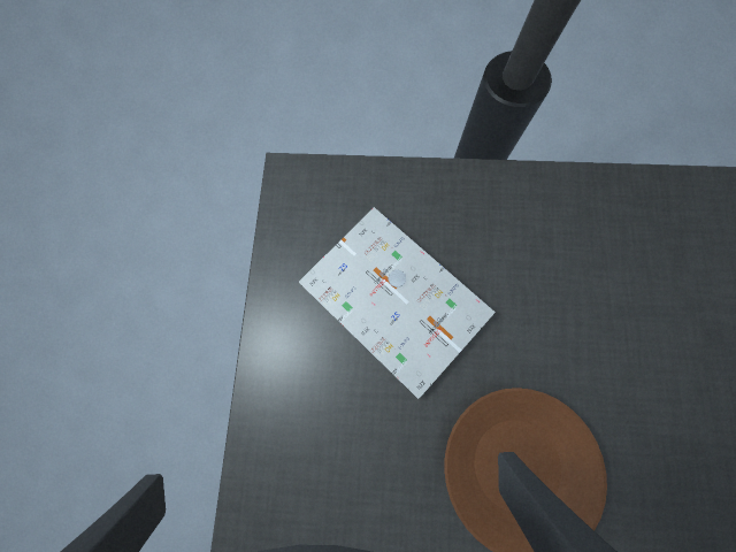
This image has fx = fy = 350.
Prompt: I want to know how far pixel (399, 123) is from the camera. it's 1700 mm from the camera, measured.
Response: 1700 mm from the camera.

